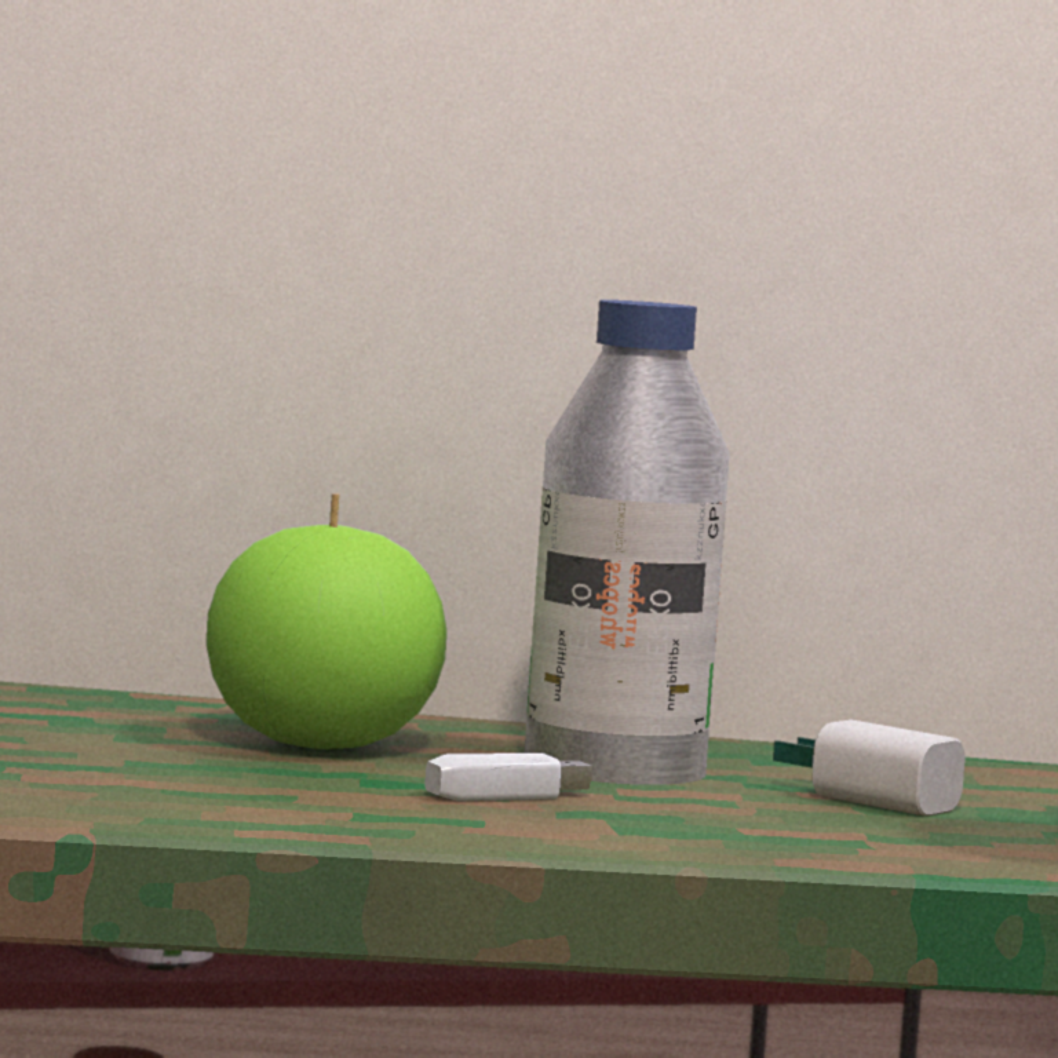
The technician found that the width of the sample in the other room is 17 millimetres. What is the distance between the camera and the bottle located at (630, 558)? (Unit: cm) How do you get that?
Real size ≈ 5.6 cm
Opposite edges: (538, 535), (723, 549)
Size in the image = √((723 − 538)² + (549 − 535)²) = 186 px
Focal length ≈ 3730 px
Distance from the camera = focal length × real size / size in the image = 3730 × 5.6 / 186 = 112.3 cm
